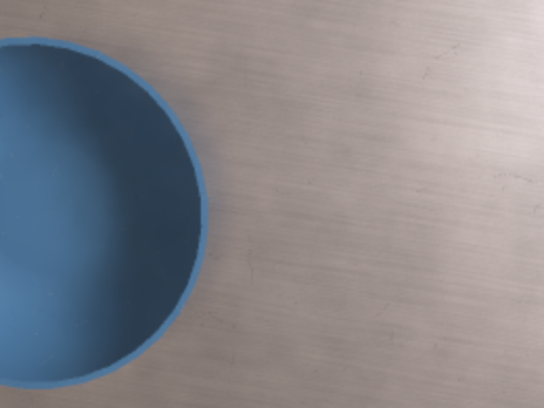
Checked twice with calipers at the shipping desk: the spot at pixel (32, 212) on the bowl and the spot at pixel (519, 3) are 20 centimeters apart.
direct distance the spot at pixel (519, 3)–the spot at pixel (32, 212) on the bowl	20 centimeters.
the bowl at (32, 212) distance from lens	34.8 centimeters.
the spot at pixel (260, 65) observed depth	35 centimeters.
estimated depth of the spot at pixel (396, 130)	35.5 centimeters.
